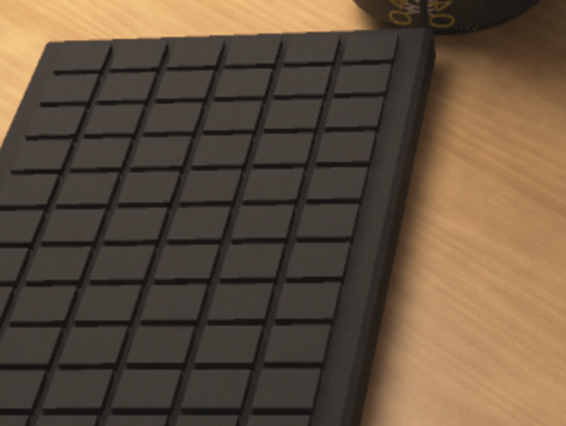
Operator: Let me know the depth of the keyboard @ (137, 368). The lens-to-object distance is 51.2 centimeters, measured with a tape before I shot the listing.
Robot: 51.2 centimeters
